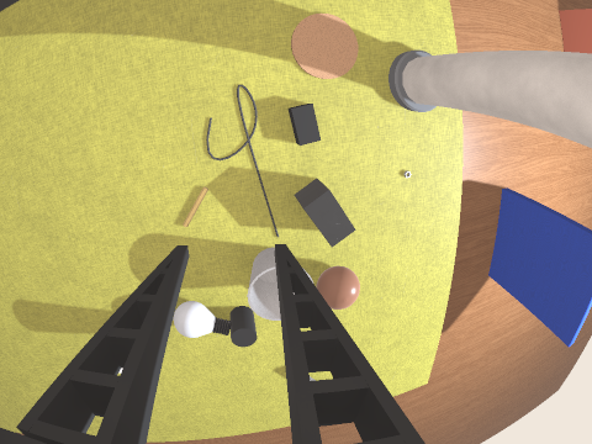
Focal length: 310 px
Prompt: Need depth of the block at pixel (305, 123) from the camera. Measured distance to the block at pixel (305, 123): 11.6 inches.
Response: 11.6 inches

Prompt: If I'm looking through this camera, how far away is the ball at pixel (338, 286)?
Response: roughly 13.5 inches

